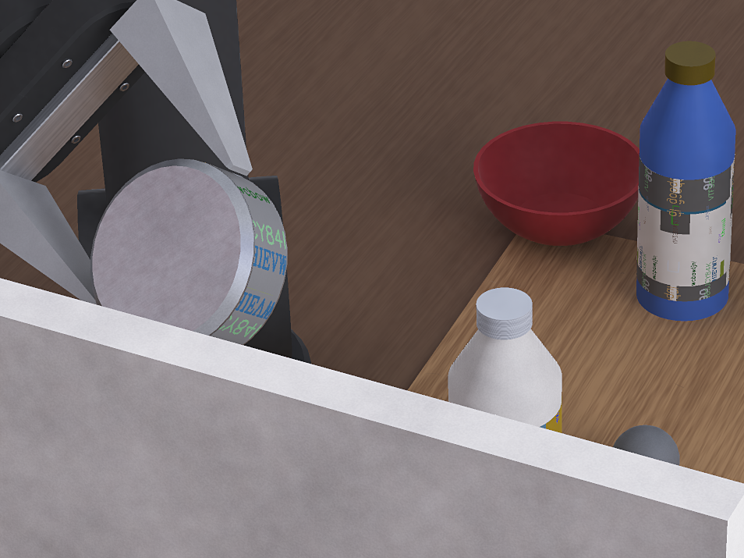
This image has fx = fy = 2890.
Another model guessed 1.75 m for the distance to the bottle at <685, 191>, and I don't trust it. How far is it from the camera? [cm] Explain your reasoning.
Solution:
True span ~ 5.7 cm
Opposite edges: (639, 179), (733, 182)
Apparent span = sqrt((733 - 639)**2 + (182 - 179)**2) = 94 px
Distance = focal length * true span / apparent span = 2890 * 5.7 / 94 = 175.2 cm
